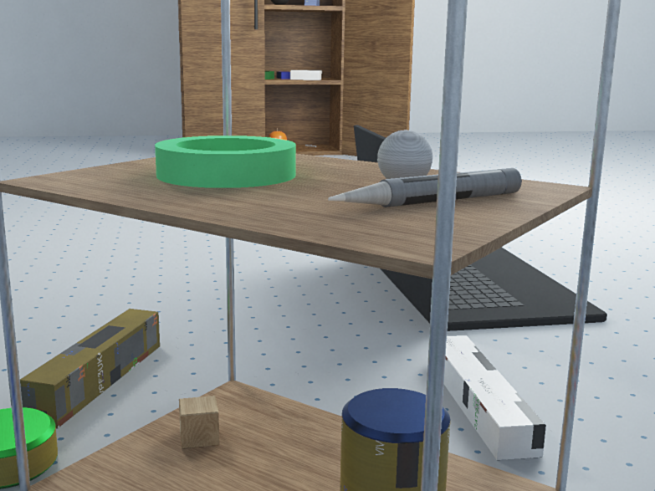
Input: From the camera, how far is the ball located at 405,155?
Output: 20.7 in.
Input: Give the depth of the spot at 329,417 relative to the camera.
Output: 28.8 in.
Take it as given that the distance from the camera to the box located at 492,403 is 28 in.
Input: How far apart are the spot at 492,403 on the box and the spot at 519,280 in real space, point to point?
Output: 18.7 in.
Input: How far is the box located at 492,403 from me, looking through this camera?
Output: 28 in.
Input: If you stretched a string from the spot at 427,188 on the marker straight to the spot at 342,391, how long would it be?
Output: 14.9 in.
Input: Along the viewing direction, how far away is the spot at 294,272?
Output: 48 in.
